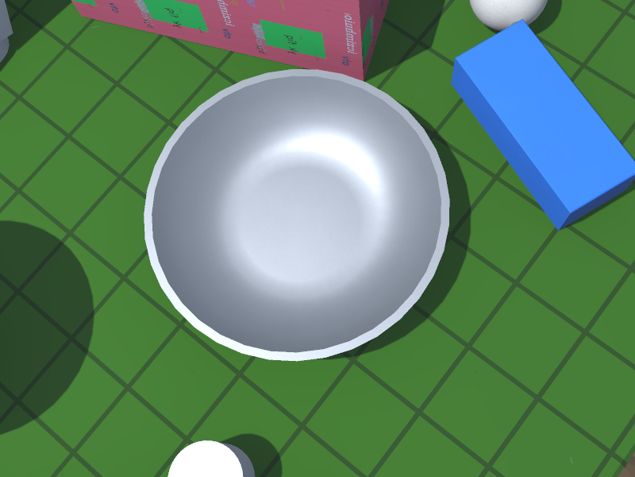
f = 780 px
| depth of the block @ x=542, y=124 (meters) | 0.291 |
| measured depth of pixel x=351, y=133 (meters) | 0.31 |
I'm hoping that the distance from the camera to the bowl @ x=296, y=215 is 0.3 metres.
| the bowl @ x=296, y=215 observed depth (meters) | 0.307 |
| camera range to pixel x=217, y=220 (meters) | 0.308 |
